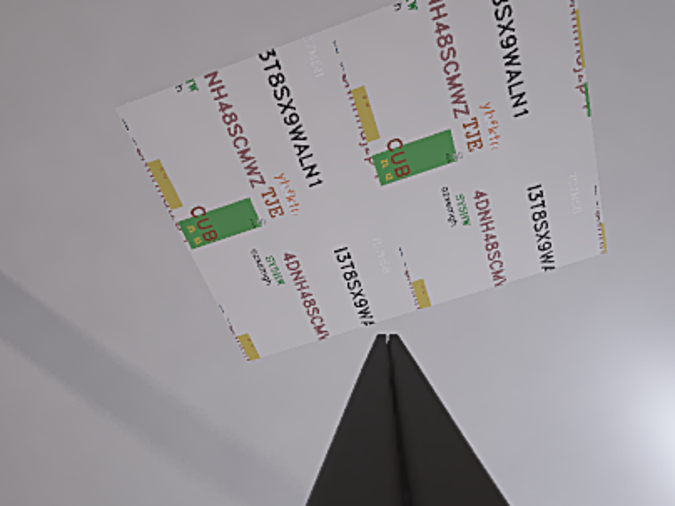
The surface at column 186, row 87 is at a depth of 0.315 meters.
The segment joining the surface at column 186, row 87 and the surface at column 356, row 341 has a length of 0.222 meters.
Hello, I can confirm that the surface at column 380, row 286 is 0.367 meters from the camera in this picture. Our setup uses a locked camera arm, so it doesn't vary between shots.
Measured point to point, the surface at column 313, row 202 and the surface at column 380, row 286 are 0.083 meters apart.
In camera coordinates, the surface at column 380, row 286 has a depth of 0.367 meters.
